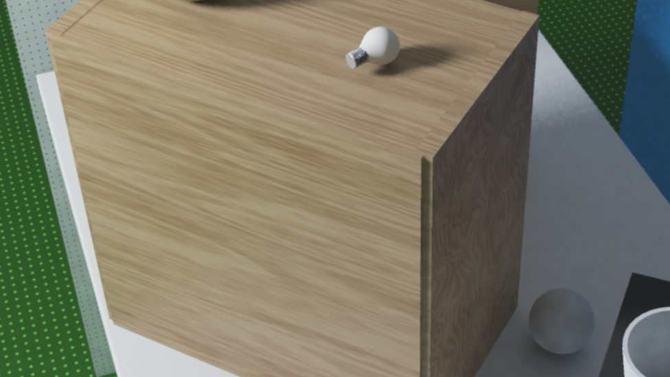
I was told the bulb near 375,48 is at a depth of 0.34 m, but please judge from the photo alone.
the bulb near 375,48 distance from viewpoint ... 0.962 m
